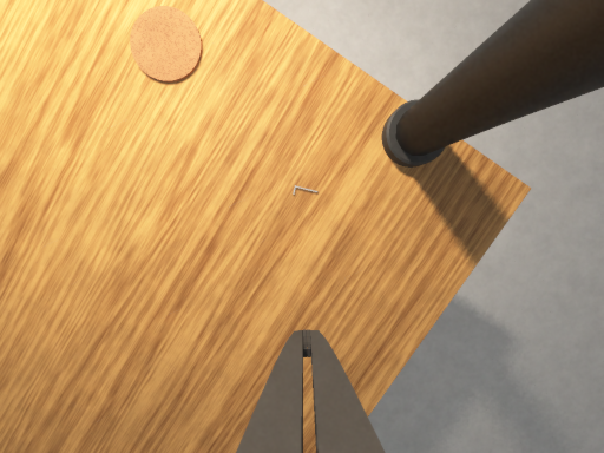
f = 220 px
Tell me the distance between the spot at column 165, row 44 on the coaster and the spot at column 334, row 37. 96 centimetres.
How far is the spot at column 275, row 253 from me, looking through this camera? 33 centimetres.
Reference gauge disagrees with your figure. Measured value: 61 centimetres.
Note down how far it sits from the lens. 61 centimetres.
